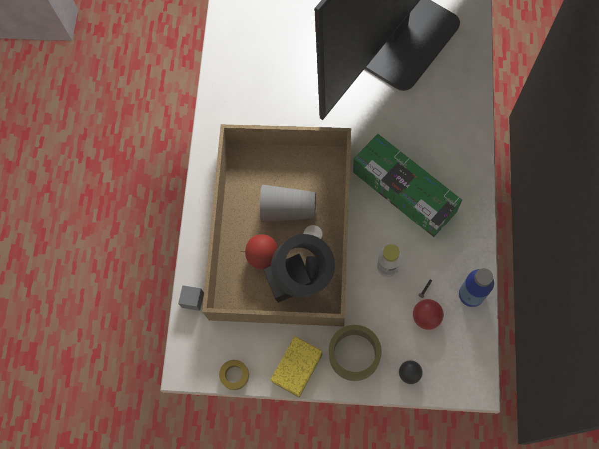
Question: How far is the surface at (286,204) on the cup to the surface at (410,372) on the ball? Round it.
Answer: 0.4m

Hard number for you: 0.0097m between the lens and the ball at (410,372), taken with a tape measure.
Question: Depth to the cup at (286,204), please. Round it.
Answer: 1.4m

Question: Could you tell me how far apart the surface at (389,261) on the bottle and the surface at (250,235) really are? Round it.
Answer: 0.3m

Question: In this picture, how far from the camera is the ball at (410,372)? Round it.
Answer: It looks closer to 1.4m, so I'd double-check that 0.0097m.

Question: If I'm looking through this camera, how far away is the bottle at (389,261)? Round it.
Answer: 1.4m

